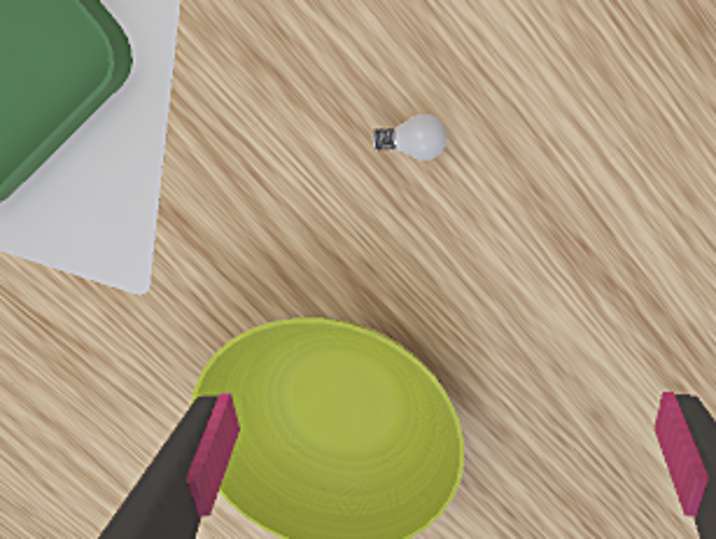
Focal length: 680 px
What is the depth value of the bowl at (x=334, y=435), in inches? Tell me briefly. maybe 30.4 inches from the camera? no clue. 20.5 inches or so.
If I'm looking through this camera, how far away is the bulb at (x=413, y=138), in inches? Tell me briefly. Close to 15.9 inches.
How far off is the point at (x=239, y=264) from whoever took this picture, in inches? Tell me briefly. Its depth is about 19.4 inches.
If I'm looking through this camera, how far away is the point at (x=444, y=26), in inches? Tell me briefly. I'd estimate 15.9 inches.
